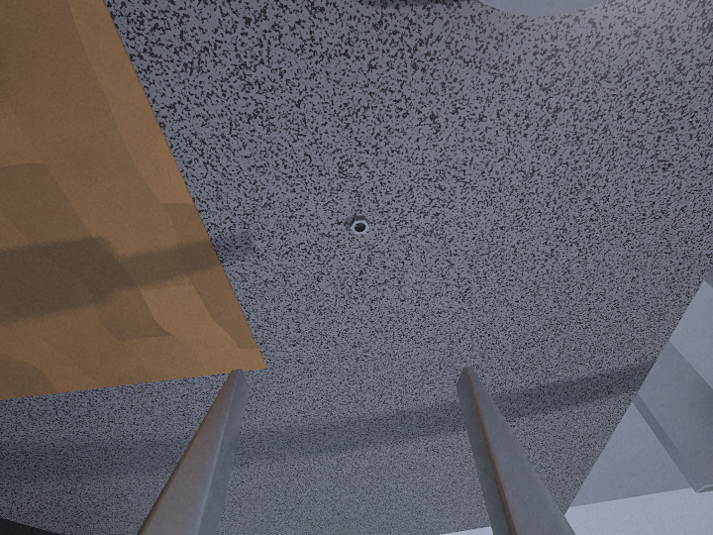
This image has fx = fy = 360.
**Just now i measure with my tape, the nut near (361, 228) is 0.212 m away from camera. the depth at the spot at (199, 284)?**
0.232 m

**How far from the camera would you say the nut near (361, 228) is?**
0.212 m

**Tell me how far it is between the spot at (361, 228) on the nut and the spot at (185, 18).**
0.125 m

